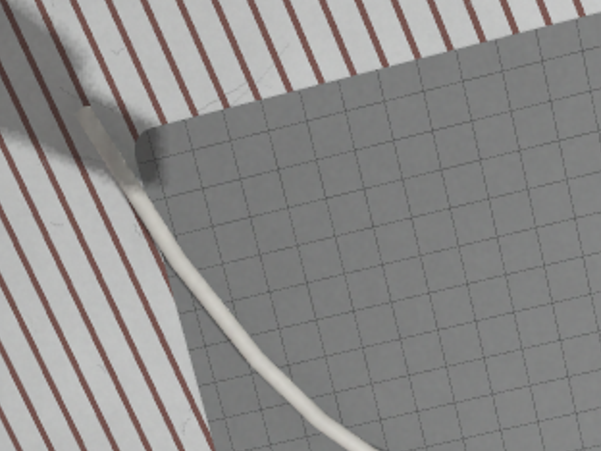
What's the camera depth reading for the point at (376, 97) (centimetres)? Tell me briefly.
Roughly 28 cm from the viewpoint.
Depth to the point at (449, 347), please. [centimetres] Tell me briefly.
Somewhere near 29 cm.
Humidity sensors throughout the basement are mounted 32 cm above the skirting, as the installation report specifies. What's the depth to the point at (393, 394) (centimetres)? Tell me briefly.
It's 29 cm away.
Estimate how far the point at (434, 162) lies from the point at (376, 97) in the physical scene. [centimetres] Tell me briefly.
About 3 cm.
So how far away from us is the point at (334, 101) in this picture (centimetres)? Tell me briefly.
Its depth is about 28 cm.
